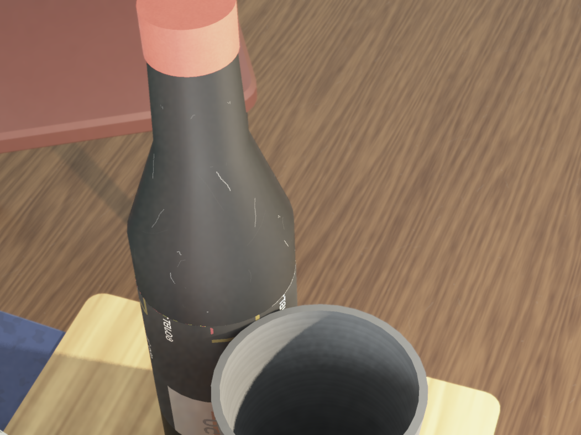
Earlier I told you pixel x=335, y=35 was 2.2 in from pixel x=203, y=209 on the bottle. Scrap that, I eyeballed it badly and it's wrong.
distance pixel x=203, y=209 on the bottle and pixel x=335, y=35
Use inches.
It comes to 71.9 in.

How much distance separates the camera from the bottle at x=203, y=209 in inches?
Somewhere near 14.4 in.

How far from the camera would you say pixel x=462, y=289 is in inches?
Around 66 in.

